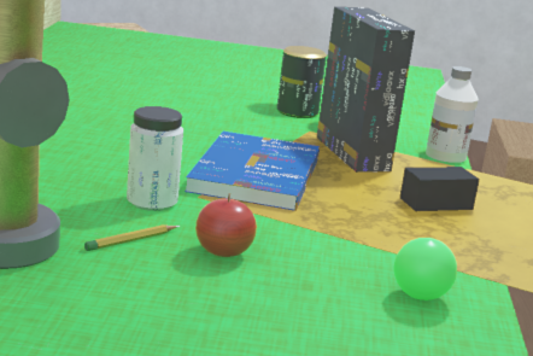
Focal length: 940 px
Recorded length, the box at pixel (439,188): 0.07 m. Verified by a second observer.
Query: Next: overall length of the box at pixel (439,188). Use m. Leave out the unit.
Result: 0.07
